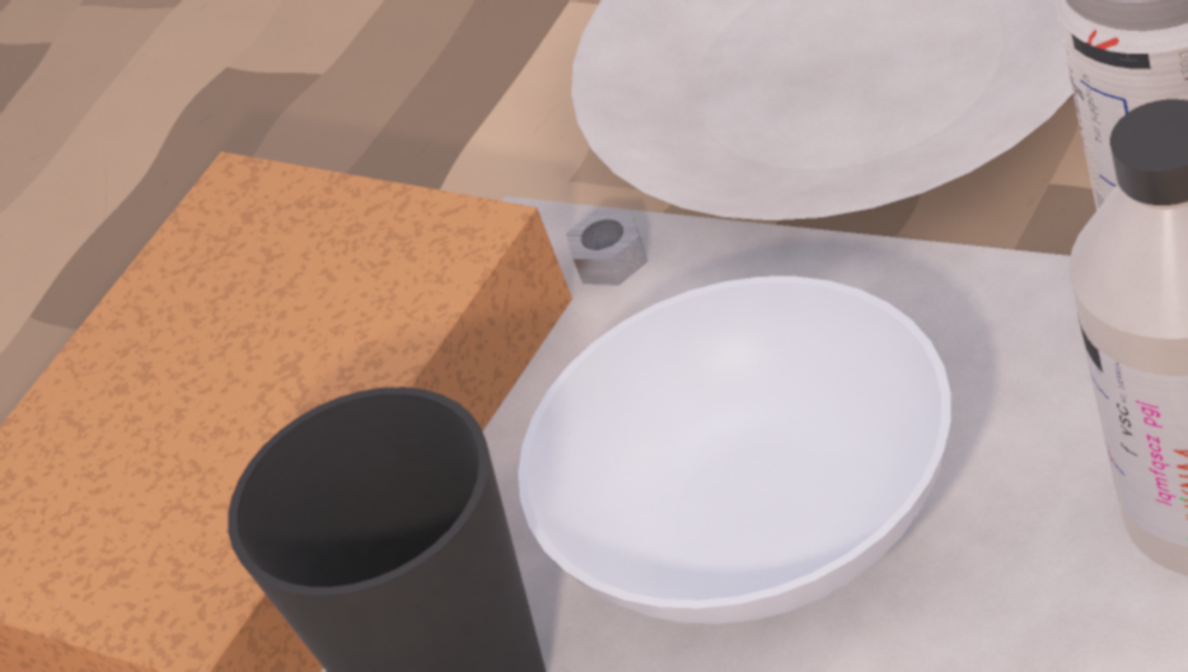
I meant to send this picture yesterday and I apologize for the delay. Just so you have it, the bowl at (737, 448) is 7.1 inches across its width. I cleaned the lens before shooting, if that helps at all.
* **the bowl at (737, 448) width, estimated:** 7.1 inches
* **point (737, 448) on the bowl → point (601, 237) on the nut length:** 6.4 inches
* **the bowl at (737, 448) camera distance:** 47.5 inches
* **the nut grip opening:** 1.3 inches
